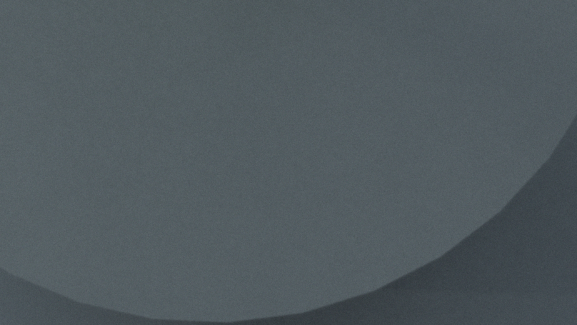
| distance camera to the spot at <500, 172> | 32 cm |
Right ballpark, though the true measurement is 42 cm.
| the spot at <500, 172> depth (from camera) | 42 cm |
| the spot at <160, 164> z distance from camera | 42 cm |
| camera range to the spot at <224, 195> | 42 cm |
